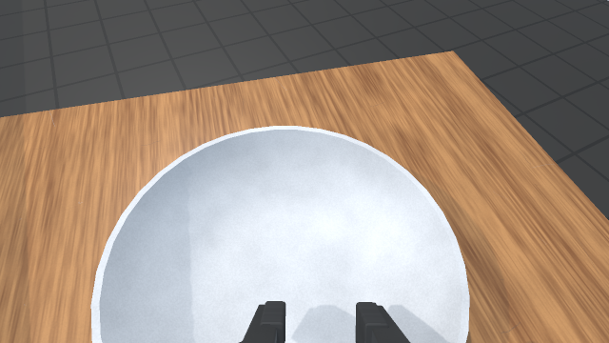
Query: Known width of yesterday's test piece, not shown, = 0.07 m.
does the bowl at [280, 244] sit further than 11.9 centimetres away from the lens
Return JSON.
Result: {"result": true}
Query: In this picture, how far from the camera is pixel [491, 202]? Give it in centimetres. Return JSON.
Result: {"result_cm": 21}
